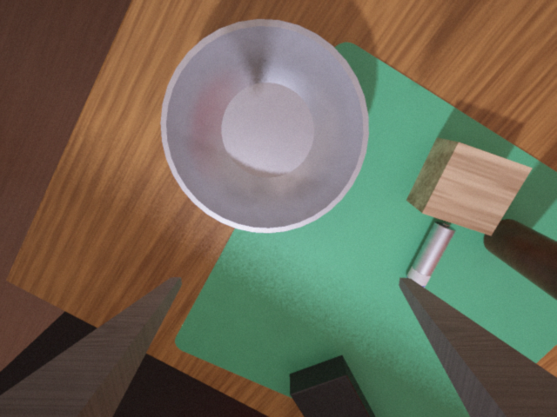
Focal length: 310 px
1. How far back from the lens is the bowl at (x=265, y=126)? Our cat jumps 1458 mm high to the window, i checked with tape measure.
198 mm
